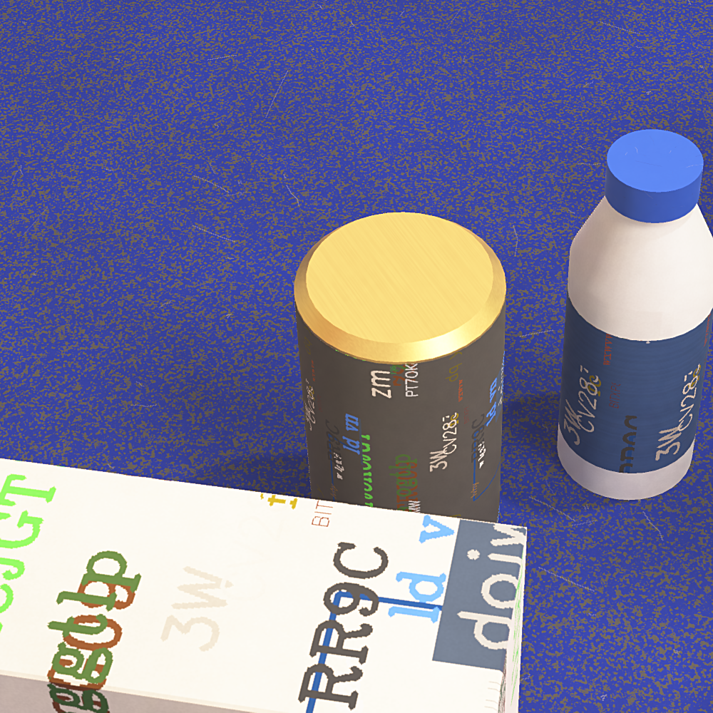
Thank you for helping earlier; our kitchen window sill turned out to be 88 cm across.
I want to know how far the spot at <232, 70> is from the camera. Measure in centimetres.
Looks like 84.3 cm.
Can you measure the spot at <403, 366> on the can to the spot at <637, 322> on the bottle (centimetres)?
Roughly 8.9 cm.
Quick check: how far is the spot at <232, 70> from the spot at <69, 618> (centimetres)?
They're about 44.7 cm apart.
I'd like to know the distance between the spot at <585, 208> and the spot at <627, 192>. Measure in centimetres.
Estimated: 19.7 cm.
